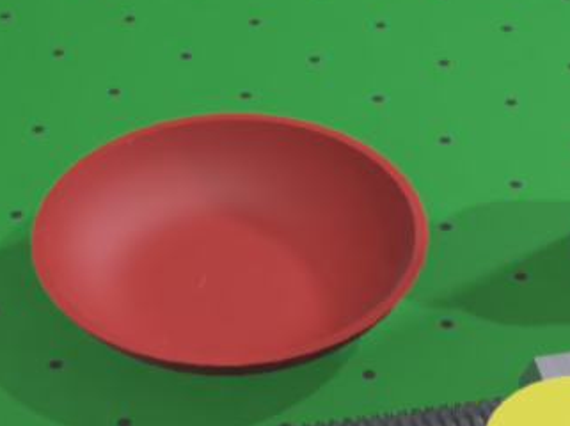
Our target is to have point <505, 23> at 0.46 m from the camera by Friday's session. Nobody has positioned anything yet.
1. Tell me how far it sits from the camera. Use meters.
~0.597 m
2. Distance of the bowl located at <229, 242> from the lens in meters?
~0.51 m
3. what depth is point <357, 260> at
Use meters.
~0.5 m
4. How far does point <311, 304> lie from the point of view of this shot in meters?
~0.49 m
